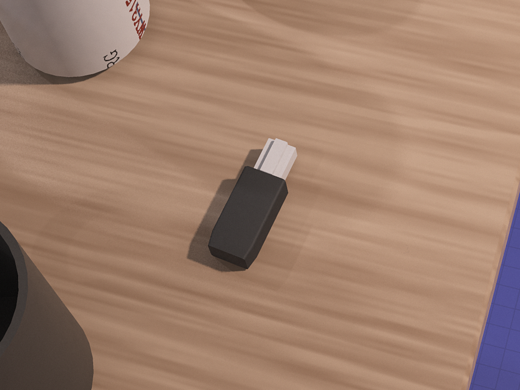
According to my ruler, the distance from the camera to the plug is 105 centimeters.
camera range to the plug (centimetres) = 105
